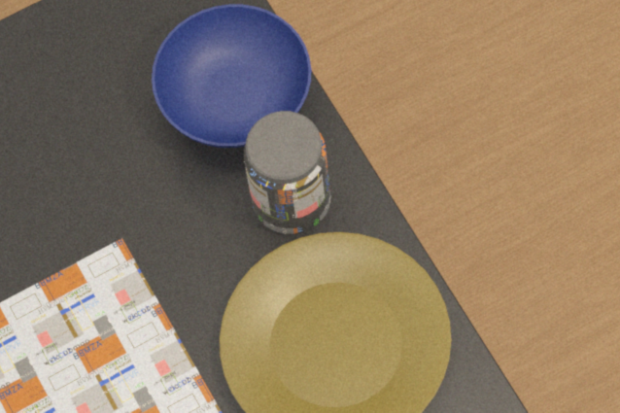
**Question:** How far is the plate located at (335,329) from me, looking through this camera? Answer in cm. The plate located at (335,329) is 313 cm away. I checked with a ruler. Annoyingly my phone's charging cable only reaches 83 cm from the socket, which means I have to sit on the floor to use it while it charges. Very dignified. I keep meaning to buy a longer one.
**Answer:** 313

